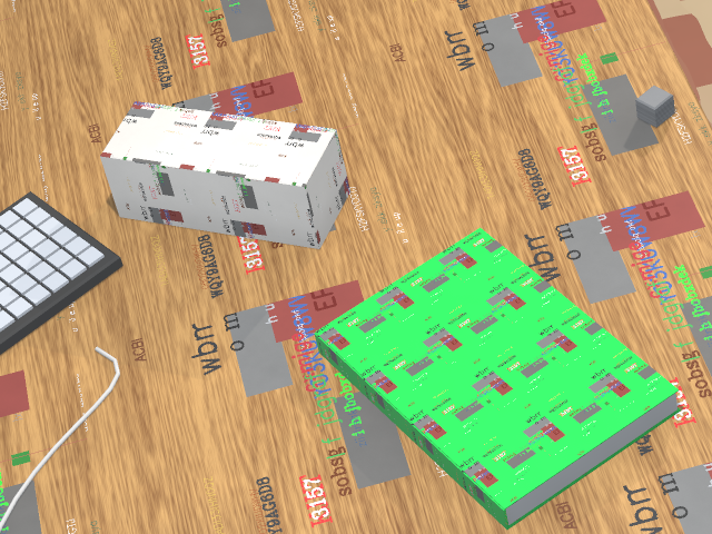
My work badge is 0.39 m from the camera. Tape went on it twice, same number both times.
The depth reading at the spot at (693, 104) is 2 m.
